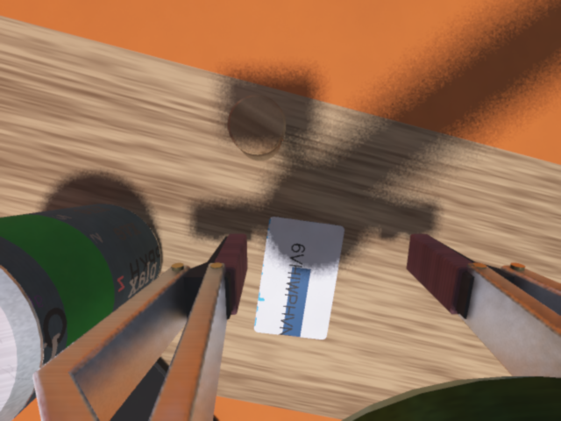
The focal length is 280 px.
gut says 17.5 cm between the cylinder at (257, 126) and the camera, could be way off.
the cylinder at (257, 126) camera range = 14 cm
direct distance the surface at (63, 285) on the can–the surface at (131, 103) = 12.8 cm
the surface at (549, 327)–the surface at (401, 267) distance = 13.1 cm
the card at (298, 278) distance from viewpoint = 20.1 cm
